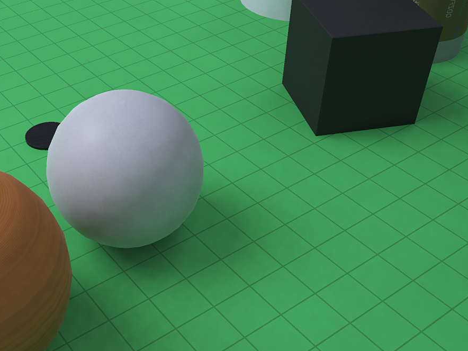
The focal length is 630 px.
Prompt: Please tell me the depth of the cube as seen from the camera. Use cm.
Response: Its depth is about 31.3 centimetres.

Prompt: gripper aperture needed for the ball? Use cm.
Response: 6.3 centimetres

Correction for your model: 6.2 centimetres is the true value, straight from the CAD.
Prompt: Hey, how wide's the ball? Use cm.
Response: 6.2 centimetres wide.

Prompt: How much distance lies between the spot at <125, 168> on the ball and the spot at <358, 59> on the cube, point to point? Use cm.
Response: 14.7 centimetres

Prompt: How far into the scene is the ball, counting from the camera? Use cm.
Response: 22.9 centimetres.

